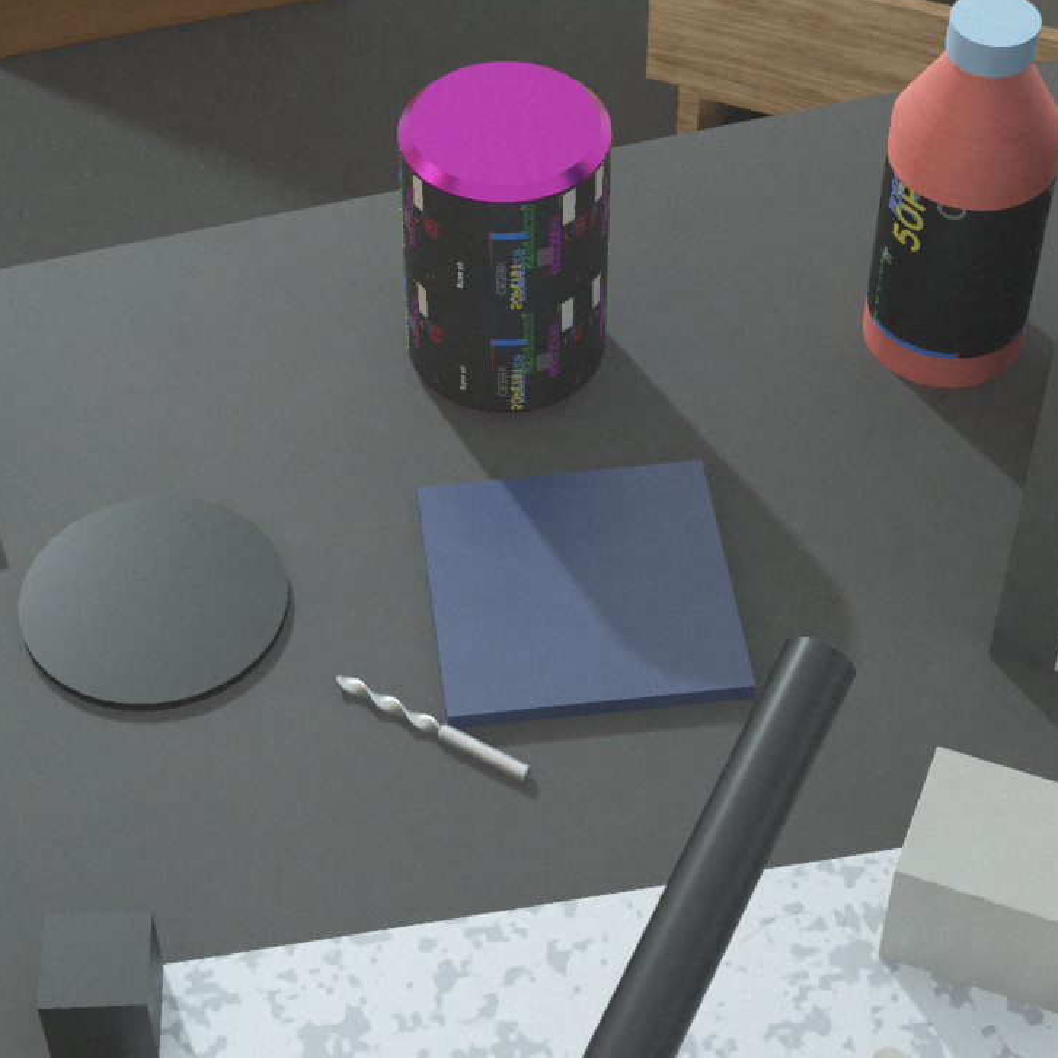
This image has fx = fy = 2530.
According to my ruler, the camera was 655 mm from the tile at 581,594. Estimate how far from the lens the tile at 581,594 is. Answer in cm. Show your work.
Depth ≈ 65.5 cm (from the question)
No estimate is needed, so the answer is 65.5 cm.
